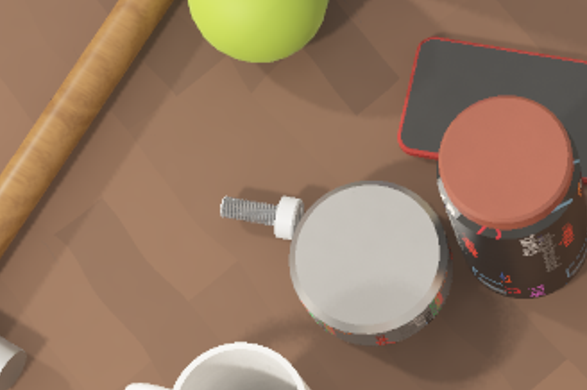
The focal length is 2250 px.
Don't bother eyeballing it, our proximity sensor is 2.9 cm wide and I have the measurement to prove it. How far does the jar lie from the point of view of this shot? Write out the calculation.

True size ≈ 6.7 cm
Endpoints: (452, 220), (581, 173)
Apparent size = sqrt((581 - 452)^2 + (220 - 173)^2) = 137 px
Depth = focal length * true size / apparent size = 2250 * 6.7 / 137 = 110.0 cm
